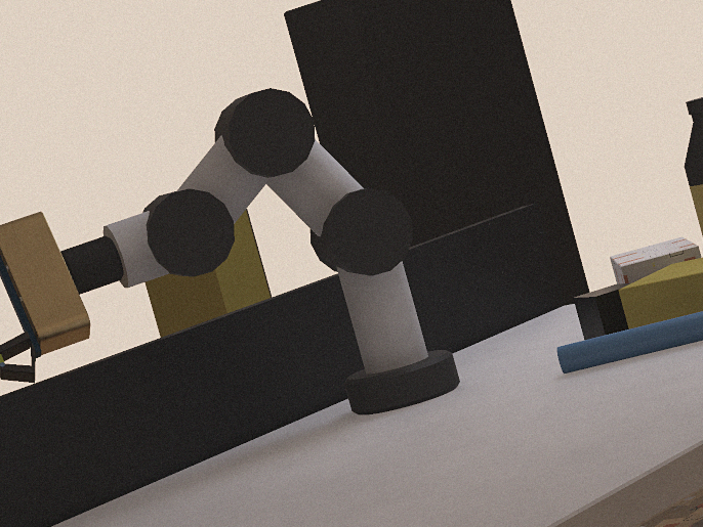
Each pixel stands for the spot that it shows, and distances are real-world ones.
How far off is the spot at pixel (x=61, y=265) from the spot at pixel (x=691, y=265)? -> ~0.59 meters
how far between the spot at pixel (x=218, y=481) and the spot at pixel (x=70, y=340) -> ~0.22 meters
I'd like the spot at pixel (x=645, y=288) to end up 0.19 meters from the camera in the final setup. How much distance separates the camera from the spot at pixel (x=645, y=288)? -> ~2.14 meters
